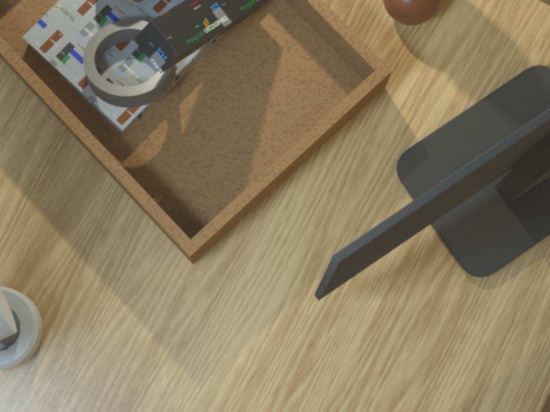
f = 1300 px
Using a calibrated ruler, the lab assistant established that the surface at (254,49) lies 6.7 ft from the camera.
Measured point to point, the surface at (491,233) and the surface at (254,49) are 1.5 ft apart.
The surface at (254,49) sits 6.7 ft from the camera.
